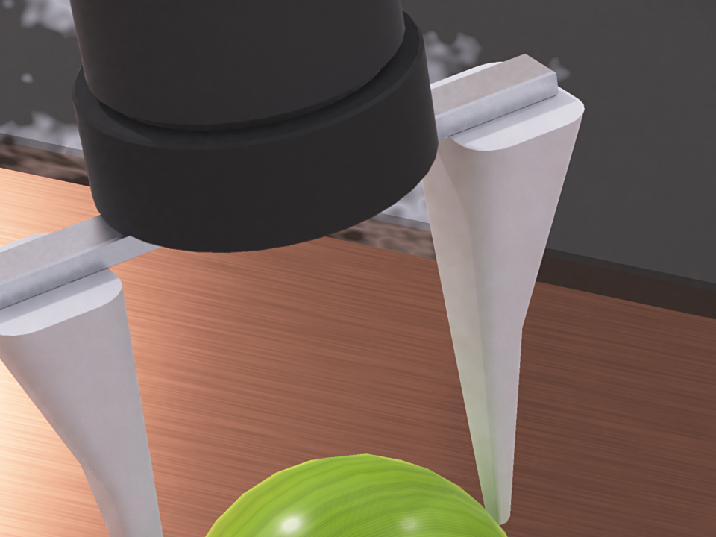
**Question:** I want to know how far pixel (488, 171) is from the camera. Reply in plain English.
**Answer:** I'd say 70 cm.

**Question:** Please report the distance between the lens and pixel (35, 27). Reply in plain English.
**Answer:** I'd estimate 113 cm.

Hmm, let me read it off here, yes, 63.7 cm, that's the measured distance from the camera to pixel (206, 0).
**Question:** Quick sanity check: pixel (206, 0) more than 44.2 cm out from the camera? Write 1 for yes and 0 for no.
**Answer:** 1

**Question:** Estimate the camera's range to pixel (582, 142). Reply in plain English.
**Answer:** 111.5 cm from the camera.

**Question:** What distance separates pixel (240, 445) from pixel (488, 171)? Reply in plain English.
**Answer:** It comes to 102.1 cm.

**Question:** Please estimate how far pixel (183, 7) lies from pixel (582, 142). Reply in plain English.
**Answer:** 48.9 cm

